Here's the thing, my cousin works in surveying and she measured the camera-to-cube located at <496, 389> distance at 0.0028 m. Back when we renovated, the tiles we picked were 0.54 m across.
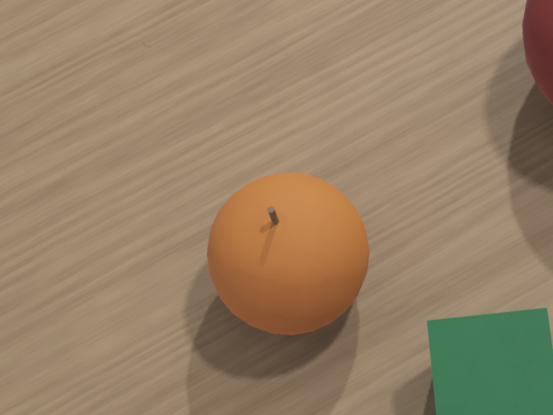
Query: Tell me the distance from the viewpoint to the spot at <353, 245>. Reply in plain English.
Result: Somewhere near 0.558 m.
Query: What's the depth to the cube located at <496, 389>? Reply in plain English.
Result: It looks closer to 0.526 m, so I'd double-check that 0.0028 m.
